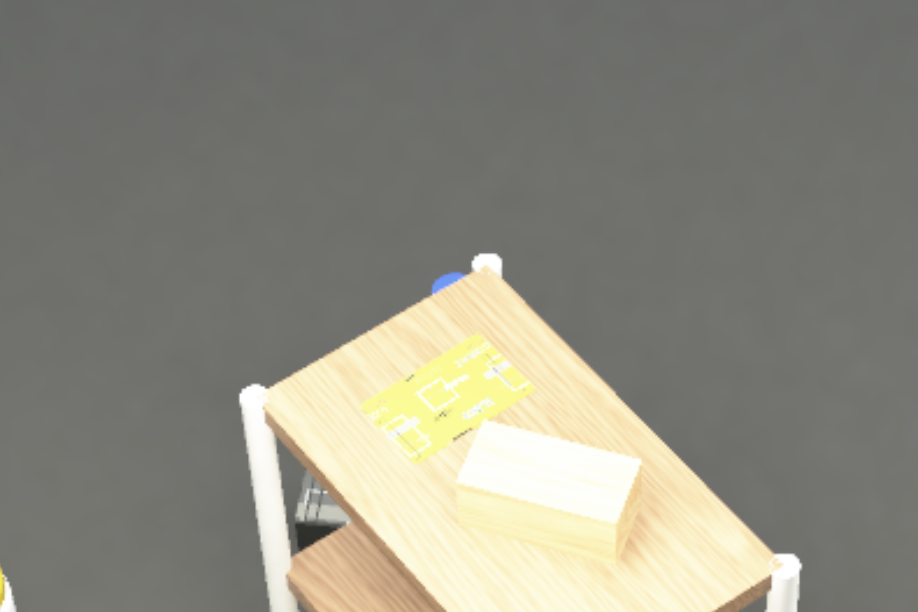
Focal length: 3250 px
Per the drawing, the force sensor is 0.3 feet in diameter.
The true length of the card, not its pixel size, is 0.3 feet.
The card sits 6.1 feet from the camera.
